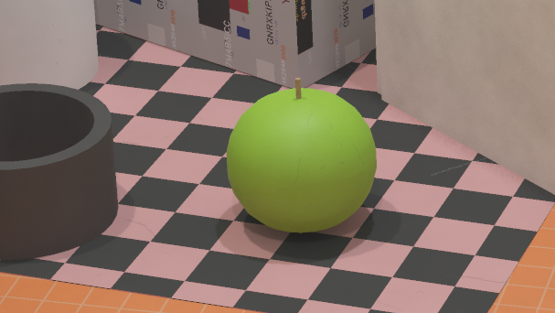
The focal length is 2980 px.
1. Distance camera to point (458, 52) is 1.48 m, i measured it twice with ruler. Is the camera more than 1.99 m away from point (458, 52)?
No.
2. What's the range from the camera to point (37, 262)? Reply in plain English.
The depth is 1.41 m.
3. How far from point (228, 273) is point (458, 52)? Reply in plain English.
Straight line: 0.18 m.
